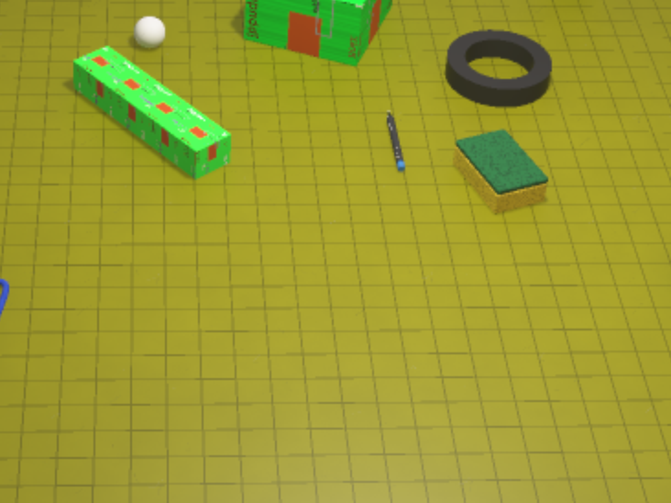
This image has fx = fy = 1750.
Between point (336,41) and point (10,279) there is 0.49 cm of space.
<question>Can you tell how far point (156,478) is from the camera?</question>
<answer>1.45 m</answer>
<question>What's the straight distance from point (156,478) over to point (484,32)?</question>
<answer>0.73 m</answer>
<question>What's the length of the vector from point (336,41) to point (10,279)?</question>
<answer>Roughly 0.49 m. The 0.49 cm figure must have the wrong number or unit.</answer>
